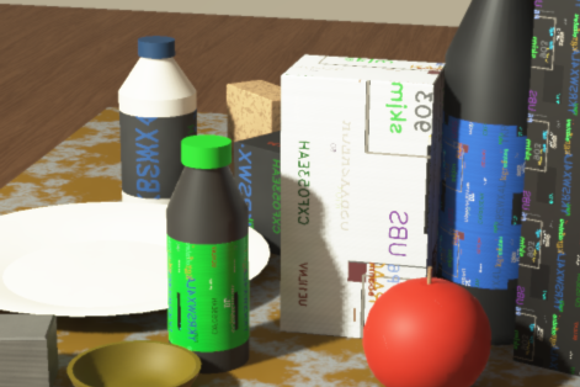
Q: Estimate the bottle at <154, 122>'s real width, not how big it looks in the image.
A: 2.4 inches.
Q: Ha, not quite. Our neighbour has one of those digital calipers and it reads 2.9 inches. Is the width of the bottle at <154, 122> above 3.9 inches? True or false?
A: False.
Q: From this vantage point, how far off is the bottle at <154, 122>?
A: 54.1 inches.
